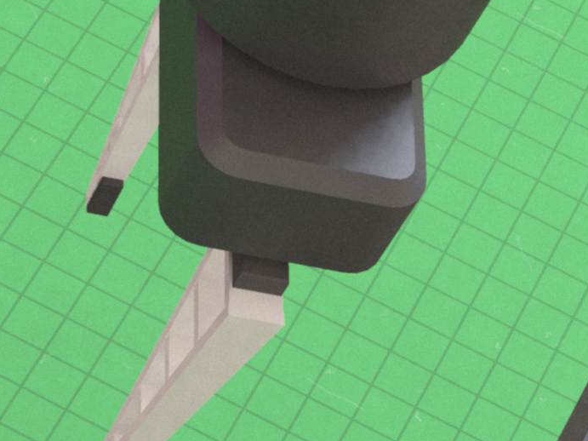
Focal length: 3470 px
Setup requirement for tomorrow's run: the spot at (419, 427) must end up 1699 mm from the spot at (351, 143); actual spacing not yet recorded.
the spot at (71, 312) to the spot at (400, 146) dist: 1228 mm
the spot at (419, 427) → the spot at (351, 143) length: 1238 mm
